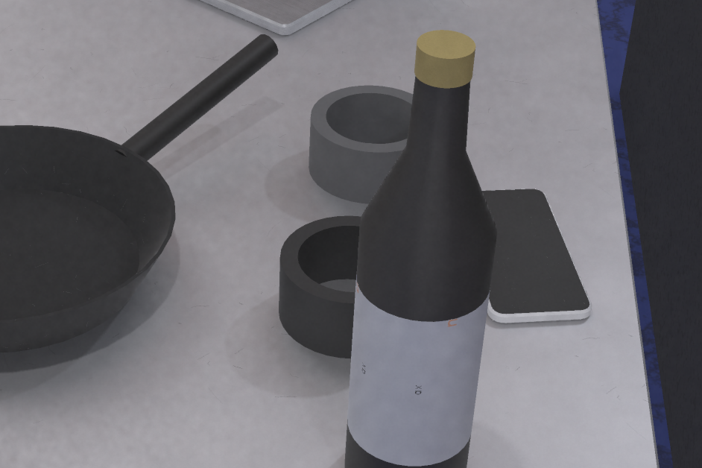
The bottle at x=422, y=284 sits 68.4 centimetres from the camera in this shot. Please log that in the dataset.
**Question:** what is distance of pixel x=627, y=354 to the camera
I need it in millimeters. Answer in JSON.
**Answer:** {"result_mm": 882}

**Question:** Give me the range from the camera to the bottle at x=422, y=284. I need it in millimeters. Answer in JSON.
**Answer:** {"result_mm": 684}

